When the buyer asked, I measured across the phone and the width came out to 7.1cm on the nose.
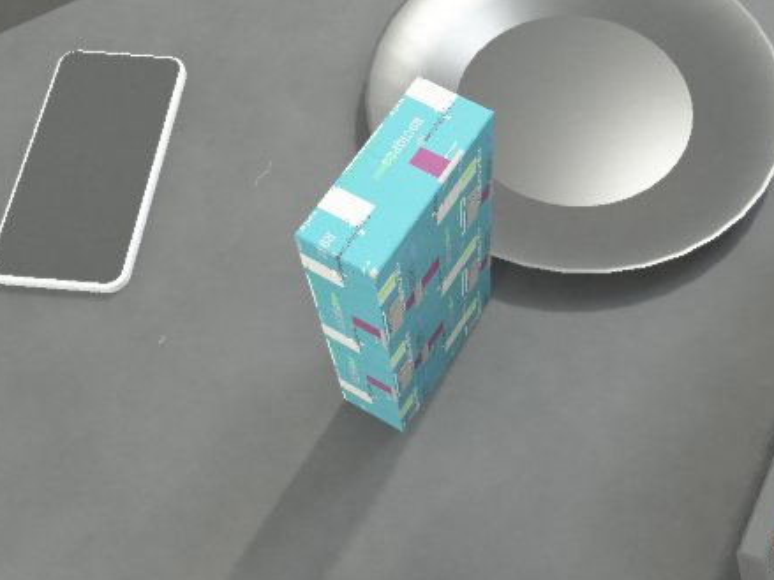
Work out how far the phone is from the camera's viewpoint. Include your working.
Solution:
Physical span = 7.1 cm, as given
Edges: (26, 153), (154, 189)
Apparent span = sqrt((154 - 26)^2 + (189 - 153)^2) = 133 px
Focal length ≈ 1020 px
Distance from the camera = focal length * physical span / apparent span = 1020 * 7.1 / 133 = 54.5 cm
